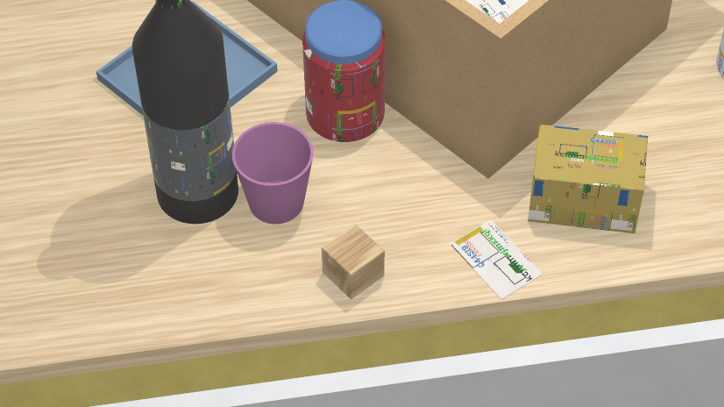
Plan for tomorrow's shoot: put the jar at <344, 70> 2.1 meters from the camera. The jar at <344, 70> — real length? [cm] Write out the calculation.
Distance from the camera ≈ 184.8 cm
Endpoints: (343, 0), (343, 141)
Apparent size = 141 − 0 = 141 px
Focal length ≈ 1740 px
Actual size = distance from the camera × apparent size ÷ focal length = 184.8 × 141 ÷ 1740 = 15.0 cm
